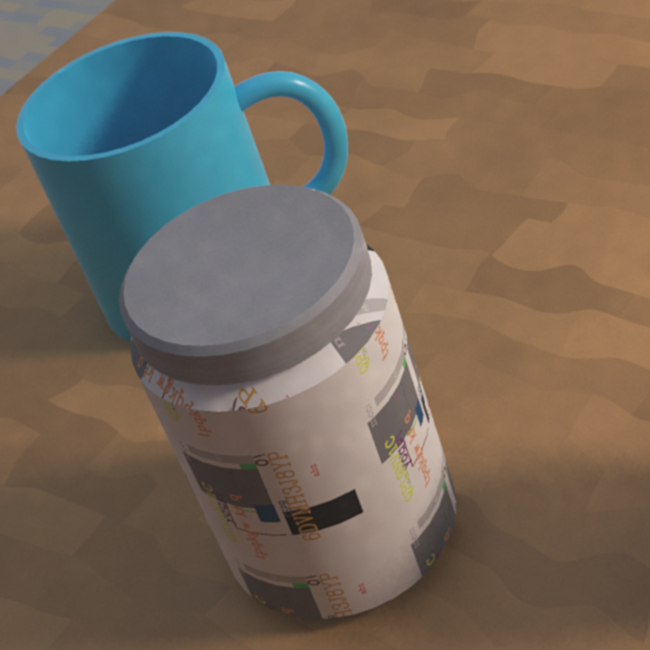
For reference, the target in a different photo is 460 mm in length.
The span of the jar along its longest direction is 135 mm.
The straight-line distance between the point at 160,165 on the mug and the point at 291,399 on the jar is 159 mm.
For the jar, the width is 76 mm.
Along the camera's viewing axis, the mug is 514 mm out.
